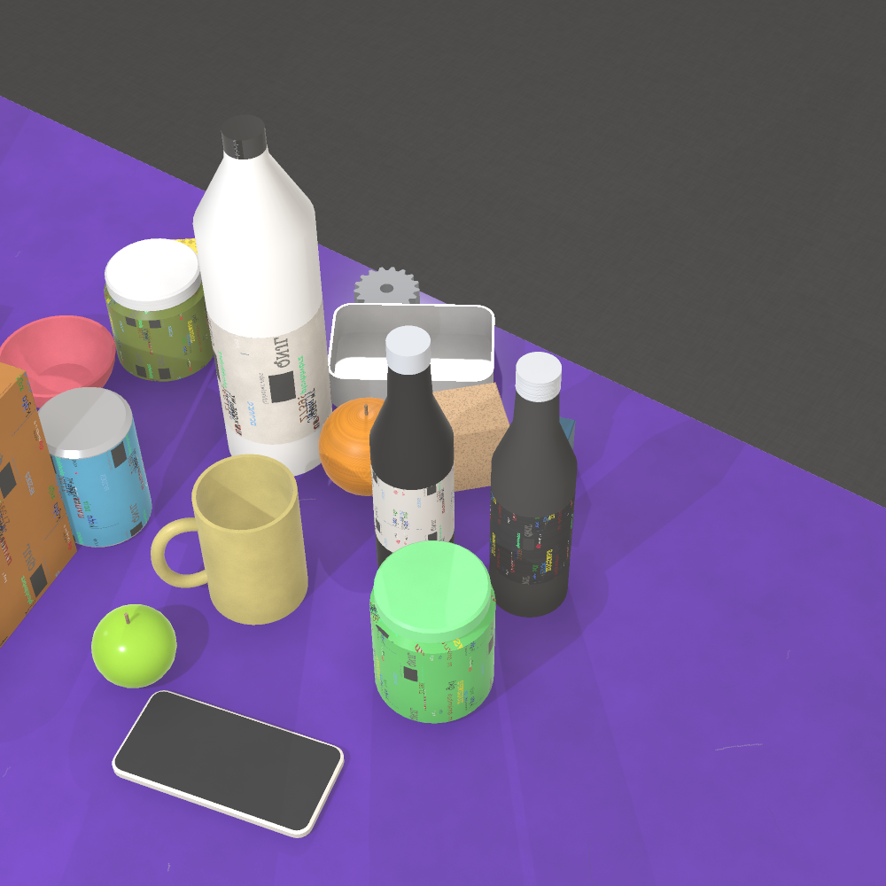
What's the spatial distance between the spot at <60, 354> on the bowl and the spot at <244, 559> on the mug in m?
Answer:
0.349 m
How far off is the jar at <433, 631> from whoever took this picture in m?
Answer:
The jar at <433, 631> sits about 1.031 m away.
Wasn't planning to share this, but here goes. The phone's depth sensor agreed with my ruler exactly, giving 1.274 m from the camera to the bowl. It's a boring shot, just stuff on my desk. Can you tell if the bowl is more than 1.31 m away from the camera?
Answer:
nope
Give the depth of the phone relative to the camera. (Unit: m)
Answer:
It's 1.012 m away.
